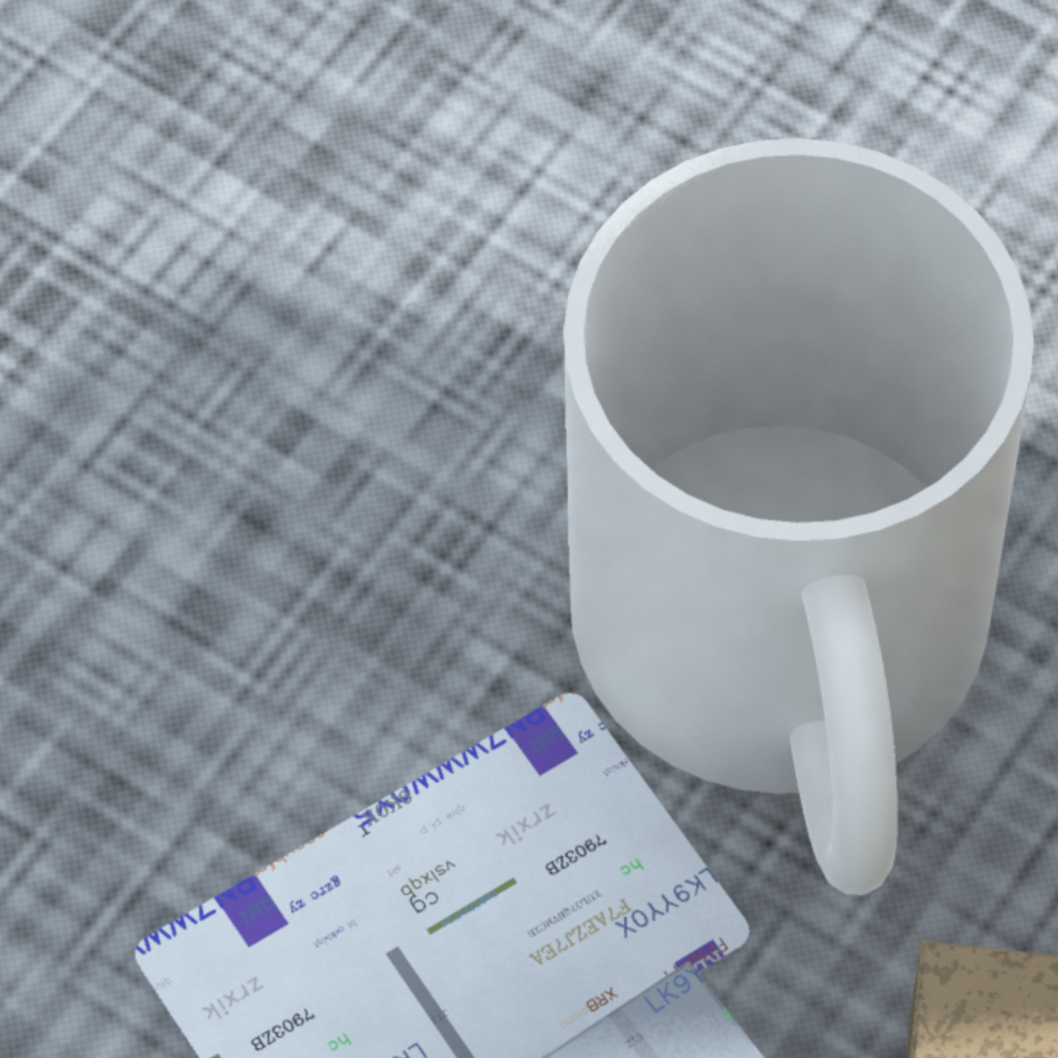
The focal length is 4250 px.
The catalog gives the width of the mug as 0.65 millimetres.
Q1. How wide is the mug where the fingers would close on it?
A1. About 69 millimetres, going by the photo. Is 0.65 millimetres a typo?

